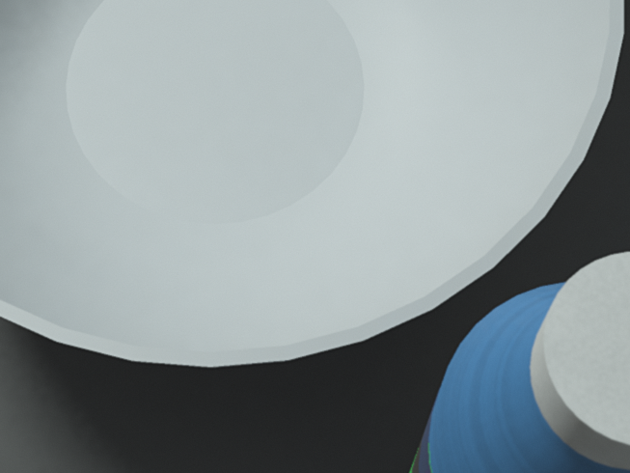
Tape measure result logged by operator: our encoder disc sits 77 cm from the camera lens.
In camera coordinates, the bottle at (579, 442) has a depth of 27 cm.
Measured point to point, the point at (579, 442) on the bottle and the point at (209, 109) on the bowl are 18 cm apart.
